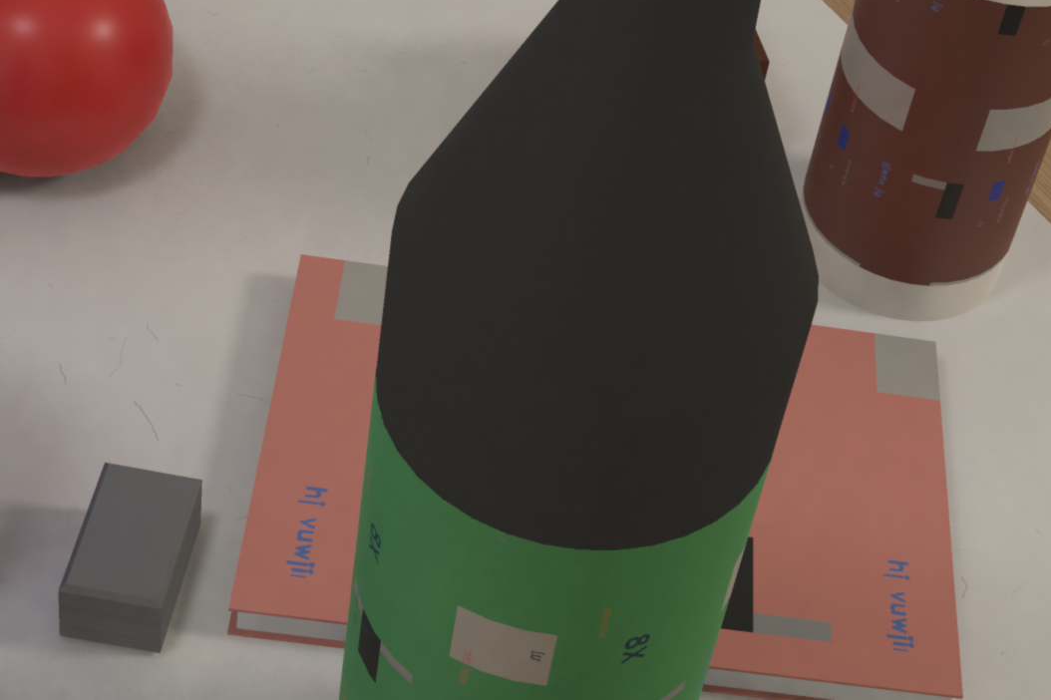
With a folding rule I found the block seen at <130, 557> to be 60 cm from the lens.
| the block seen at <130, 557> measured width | 2.9 cm. |
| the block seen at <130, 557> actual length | 4.8 cm. |
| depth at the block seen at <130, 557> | 60 cm. |
